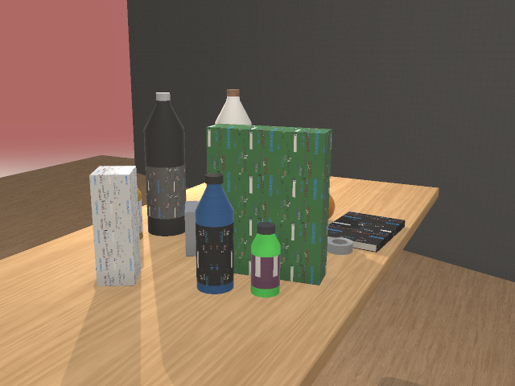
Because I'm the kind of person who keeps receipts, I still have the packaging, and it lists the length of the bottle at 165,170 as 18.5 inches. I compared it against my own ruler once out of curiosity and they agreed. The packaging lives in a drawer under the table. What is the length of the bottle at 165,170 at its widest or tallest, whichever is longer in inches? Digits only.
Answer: 18.5
